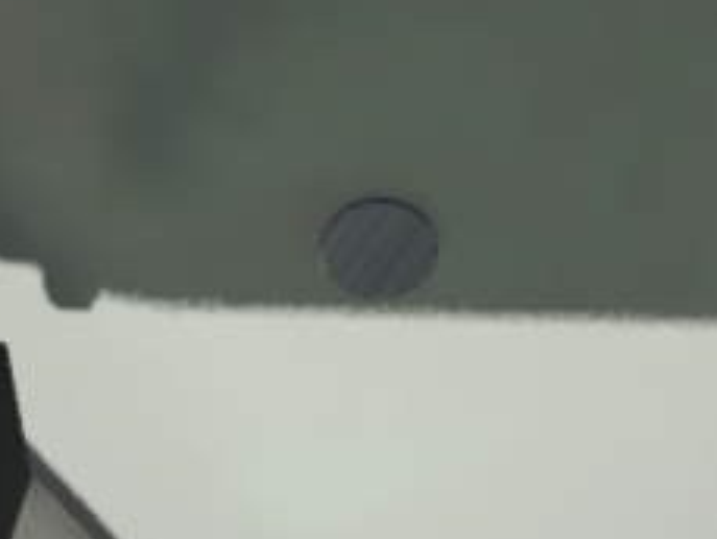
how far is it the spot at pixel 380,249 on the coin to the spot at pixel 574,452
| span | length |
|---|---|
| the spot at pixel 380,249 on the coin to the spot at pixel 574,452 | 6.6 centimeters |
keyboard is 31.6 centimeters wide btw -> 6.6 centimeters.
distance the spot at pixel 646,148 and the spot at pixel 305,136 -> 5.7 centimeters.
